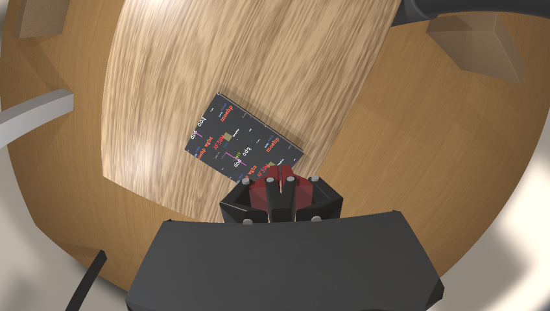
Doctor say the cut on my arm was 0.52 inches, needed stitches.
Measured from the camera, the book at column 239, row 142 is 15.3 inches away.
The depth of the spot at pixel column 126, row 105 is 14.4 inches.
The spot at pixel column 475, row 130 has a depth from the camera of 51.6 inches.
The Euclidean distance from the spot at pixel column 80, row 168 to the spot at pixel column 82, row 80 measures 38.9 inches.
